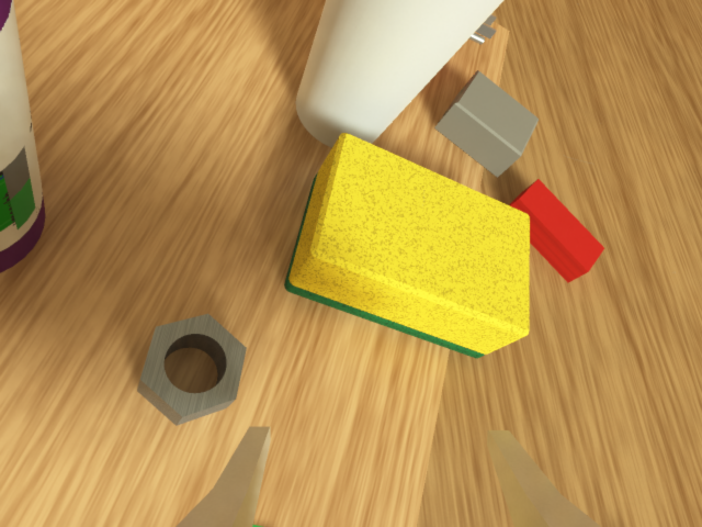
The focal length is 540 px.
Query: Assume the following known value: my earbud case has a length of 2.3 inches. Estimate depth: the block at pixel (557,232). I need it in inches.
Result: 11.5
